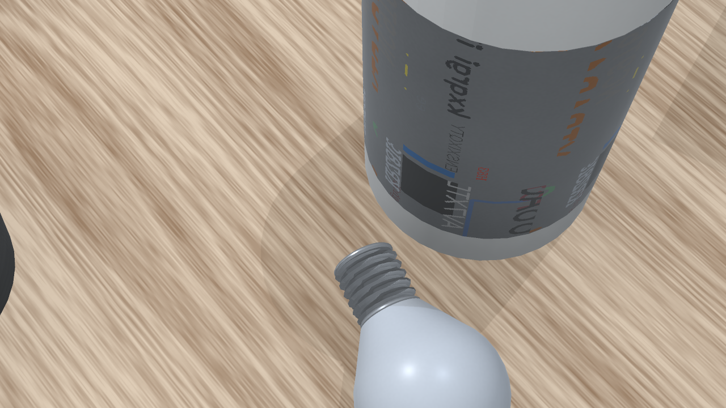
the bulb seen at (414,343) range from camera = 21.8 cm
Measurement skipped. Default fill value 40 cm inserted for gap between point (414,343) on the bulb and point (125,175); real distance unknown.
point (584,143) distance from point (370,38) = 5.3 cm
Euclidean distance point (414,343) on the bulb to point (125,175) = 10.7 cm
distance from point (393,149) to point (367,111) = 1.4 cm
